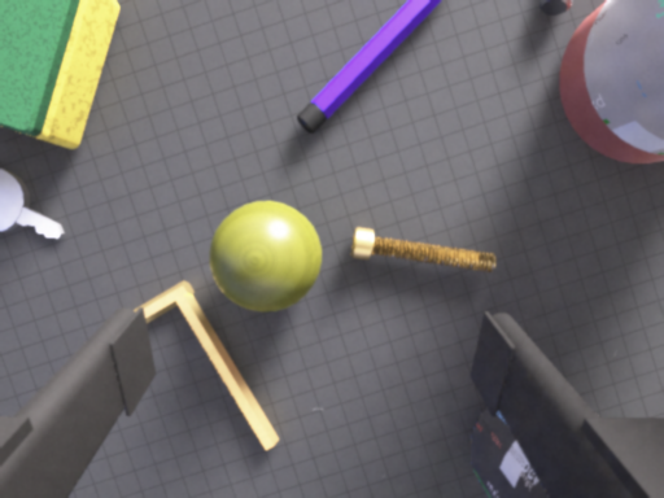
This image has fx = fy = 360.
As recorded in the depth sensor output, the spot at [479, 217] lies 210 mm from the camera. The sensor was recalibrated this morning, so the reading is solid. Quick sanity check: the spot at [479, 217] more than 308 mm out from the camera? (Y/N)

N

